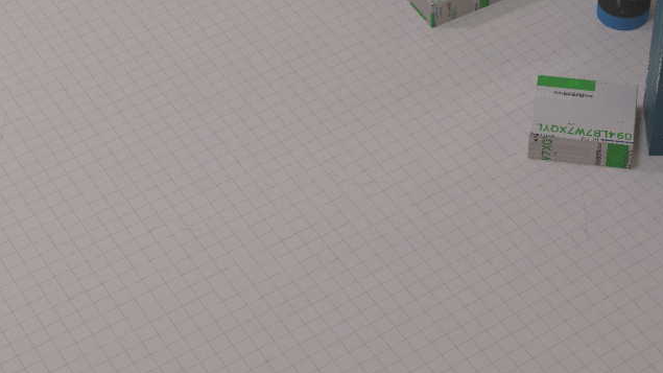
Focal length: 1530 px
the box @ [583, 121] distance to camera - 1234 mm
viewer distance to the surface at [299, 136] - 1282 mm
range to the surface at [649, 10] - 1367 mm
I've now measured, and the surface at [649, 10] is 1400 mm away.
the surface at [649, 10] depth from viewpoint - 1400 mm
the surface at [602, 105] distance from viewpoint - 1276 mm
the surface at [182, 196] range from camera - 1271 mm
